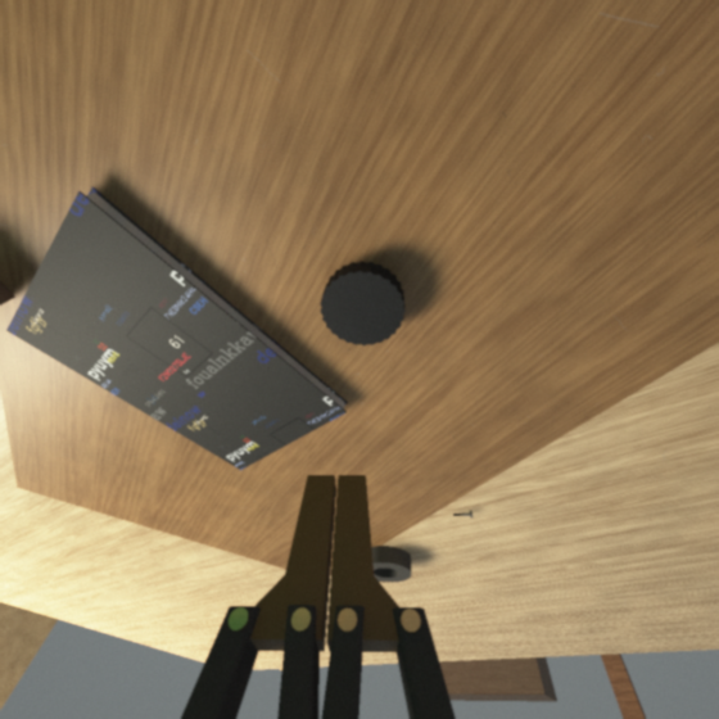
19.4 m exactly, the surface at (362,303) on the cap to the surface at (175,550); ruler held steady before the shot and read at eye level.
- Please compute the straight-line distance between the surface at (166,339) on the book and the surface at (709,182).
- 11.8 in
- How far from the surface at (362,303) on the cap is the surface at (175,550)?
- It looks closer to 19.4 in, so I'd double-check that 19.4 m.
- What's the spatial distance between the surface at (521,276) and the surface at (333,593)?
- 6.8 in
